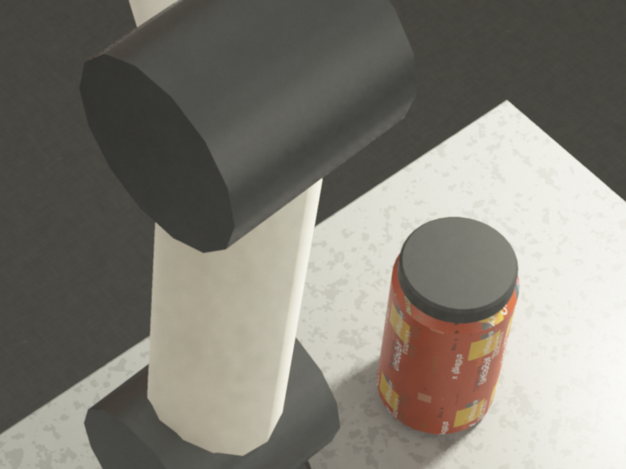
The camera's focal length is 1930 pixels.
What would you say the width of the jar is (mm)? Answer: 77 mm
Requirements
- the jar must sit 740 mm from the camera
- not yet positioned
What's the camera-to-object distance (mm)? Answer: 1189 mm
